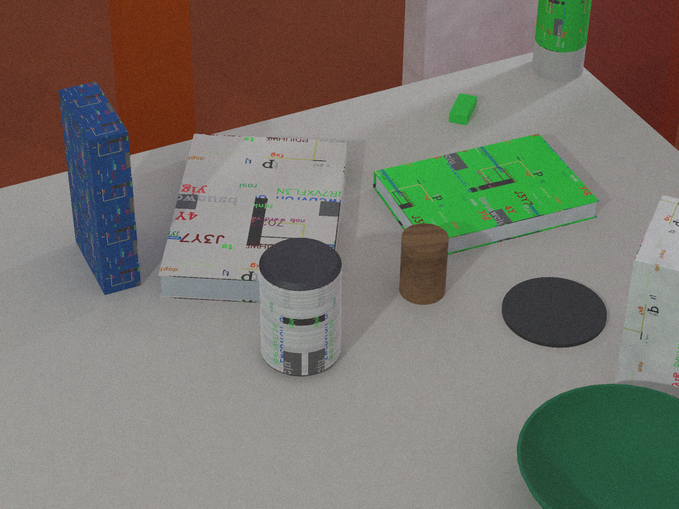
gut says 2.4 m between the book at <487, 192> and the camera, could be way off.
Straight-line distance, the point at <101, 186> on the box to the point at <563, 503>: 0.51 m.
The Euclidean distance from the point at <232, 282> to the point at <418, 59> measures 1.45 m.
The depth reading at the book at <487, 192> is 1.68 m.
